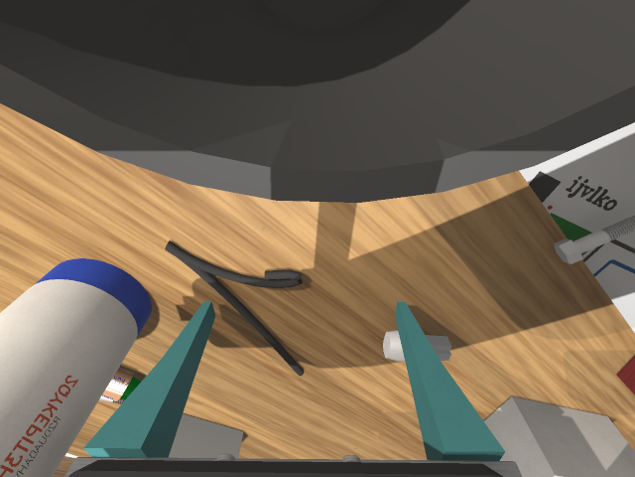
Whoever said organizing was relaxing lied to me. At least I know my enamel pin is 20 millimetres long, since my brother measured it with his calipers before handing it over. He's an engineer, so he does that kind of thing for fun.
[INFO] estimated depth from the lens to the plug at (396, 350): 158 millimetres
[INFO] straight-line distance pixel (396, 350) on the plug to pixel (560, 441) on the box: 121 millimetres
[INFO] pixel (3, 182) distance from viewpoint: 124 millimetres
